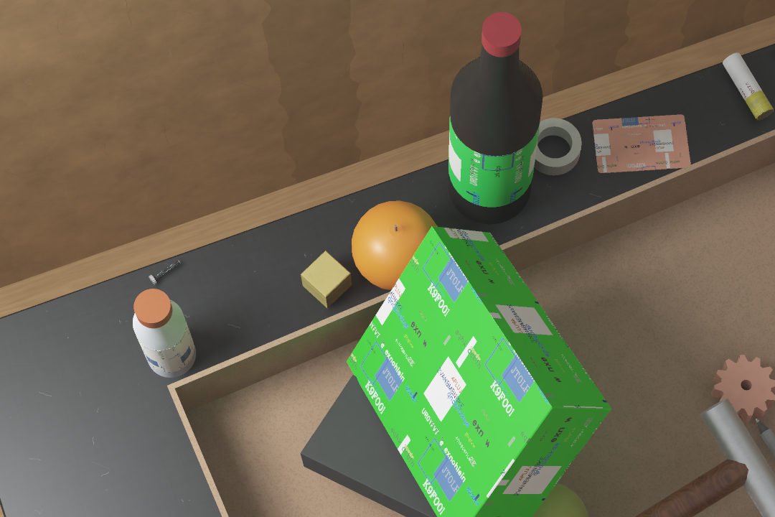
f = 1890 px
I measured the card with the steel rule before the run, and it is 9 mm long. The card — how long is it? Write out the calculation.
9 mm can't be right, so I'll go by the picture.
Distance ~ 174.0 cm
Endpoints: (594, 146), (687, 140)
Apparent span = sqrt((687 - 594)**2 + (146 - 140)**2) = 93 px
Actual span = distance * apparent span / focal length = 174.0 * 93 / 1890 = 8.6 cm
